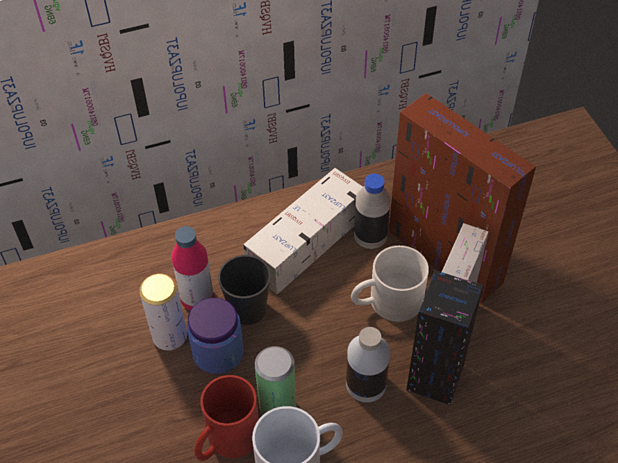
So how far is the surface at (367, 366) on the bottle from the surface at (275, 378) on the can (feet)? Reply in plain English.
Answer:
I get 0.4 feet.
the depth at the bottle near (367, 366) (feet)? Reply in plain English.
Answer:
It's roughly 4.2 feet from the lens.
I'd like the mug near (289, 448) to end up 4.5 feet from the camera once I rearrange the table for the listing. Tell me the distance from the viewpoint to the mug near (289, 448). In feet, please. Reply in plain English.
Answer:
I'd say 4.3 feet.
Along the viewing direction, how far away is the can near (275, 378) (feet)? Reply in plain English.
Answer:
It's about 4 feet away.
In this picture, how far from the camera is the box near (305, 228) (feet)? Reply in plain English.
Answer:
4.8 feet or so.
